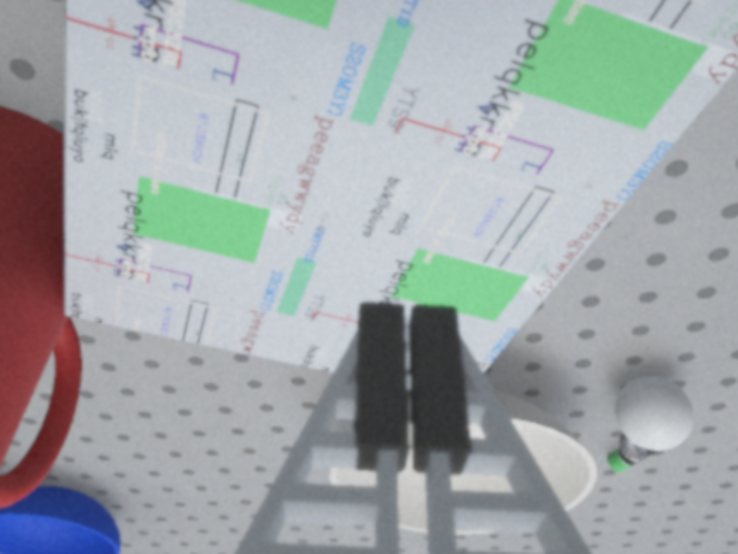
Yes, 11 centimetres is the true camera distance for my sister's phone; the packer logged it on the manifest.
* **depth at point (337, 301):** 18.8 centimetres
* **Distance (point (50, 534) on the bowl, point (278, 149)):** 40.3 centimetres
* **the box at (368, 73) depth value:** 13.3 centimetres
